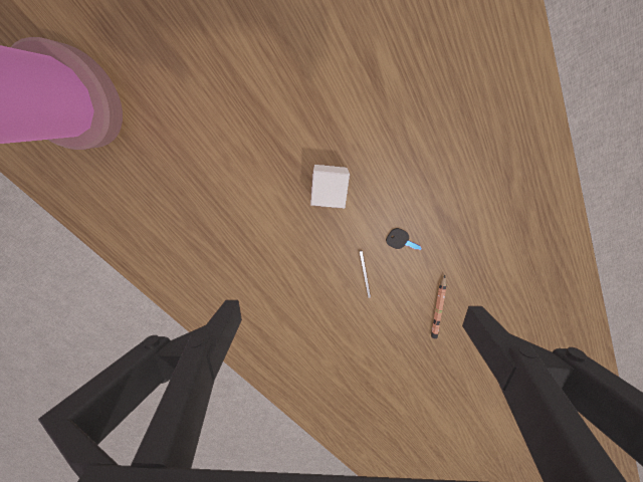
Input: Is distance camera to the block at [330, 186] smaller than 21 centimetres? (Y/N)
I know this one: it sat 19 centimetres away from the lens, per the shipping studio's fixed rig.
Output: Y
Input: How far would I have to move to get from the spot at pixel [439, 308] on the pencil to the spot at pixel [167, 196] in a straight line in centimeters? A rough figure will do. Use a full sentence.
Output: Between the spot at pixel [439, 308] on the pencil and the spot at pixel [167, 196], the distance is 29 centimetres.
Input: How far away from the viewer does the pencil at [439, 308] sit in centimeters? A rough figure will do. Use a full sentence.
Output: The pencil at [439, 308] has a depth from the camera of 27 centimetres.
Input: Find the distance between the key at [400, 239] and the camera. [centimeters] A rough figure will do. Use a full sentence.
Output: Seen from the camera, the key at [400, 239] lies at a depth of 24 centimetres.
